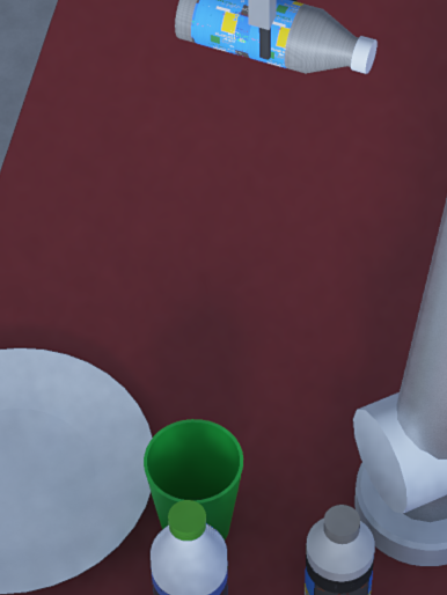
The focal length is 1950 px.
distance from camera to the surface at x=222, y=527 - 1.73 m
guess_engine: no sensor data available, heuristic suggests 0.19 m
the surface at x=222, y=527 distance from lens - 1.73 m
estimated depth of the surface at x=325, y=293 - 1.93 m
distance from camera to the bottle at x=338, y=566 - 1.64 m
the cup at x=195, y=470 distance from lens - 1.76 m
